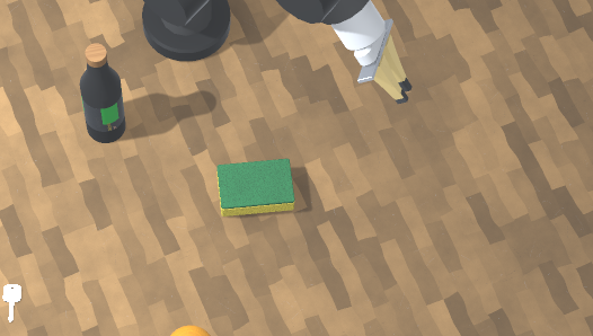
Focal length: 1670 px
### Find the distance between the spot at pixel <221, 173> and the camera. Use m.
2.49

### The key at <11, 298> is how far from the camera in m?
2.43

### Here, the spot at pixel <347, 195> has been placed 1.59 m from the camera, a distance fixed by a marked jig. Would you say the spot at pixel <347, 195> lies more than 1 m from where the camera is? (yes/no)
Yes.

